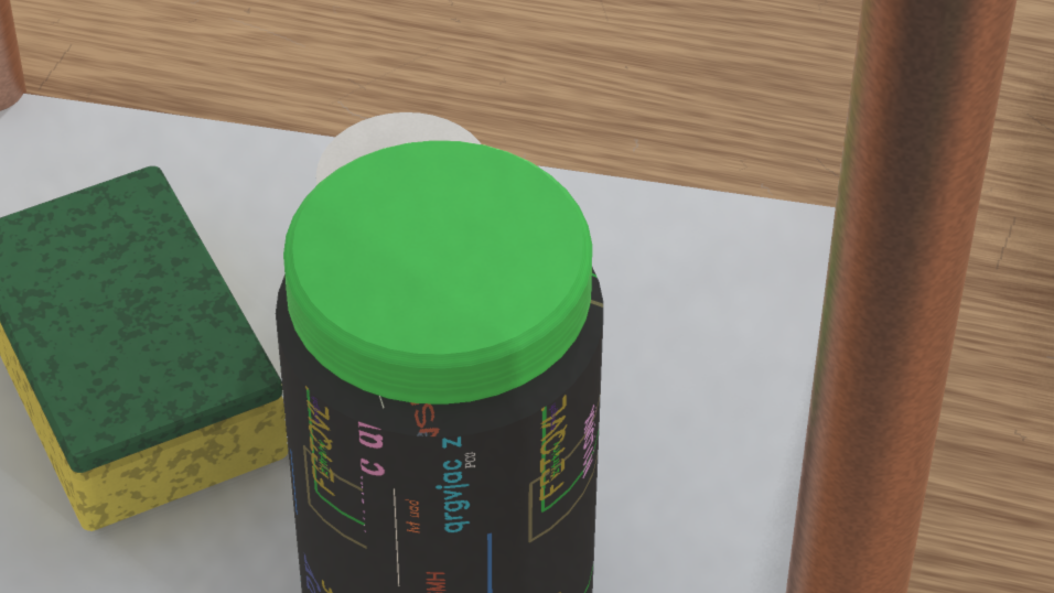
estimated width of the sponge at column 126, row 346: 6 centimeters
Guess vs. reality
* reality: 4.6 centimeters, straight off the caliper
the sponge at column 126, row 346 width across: 4.6 centimeters
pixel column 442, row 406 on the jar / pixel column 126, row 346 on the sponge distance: 12.2 centimeters
